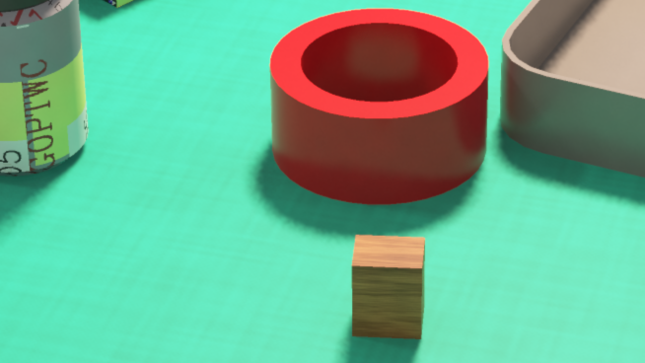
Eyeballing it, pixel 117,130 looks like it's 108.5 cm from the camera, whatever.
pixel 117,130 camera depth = 123.7 cm
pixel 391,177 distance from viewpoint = 116.9 cm
